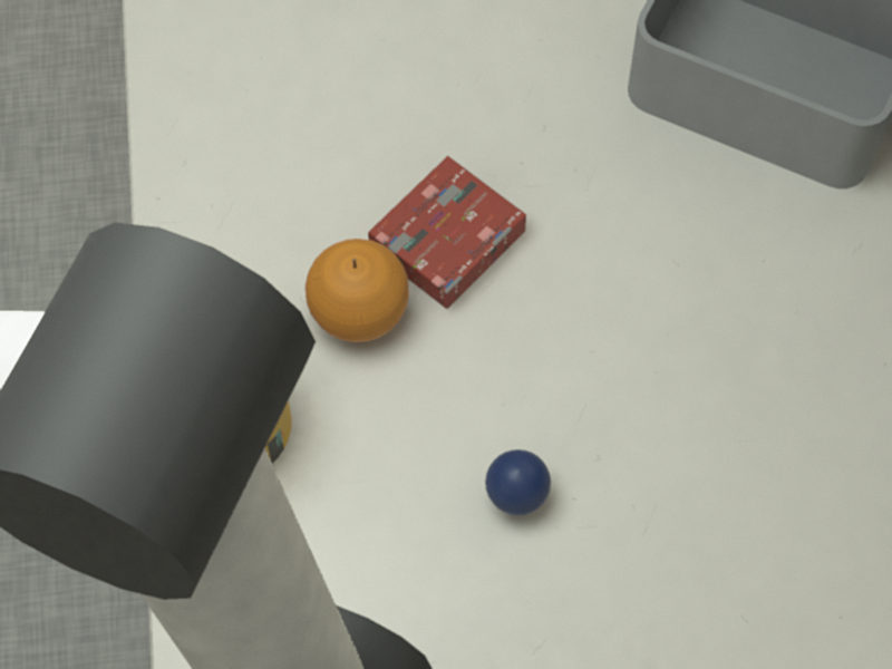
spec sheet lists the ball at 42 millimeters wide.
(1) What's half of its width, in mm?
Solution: It works out to 21 millimeters.
